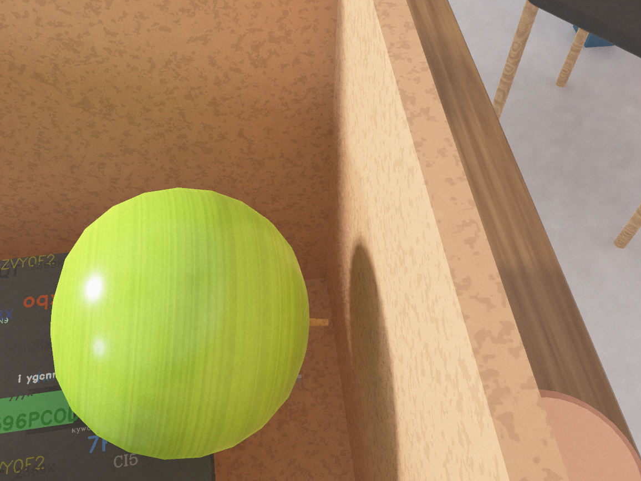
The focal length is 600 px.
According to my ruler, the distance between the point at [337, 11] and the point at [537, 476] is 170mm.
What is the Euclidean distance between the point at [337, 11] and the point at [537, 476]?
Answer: 170mm
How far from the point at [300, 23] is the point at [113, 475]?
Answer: 171mm
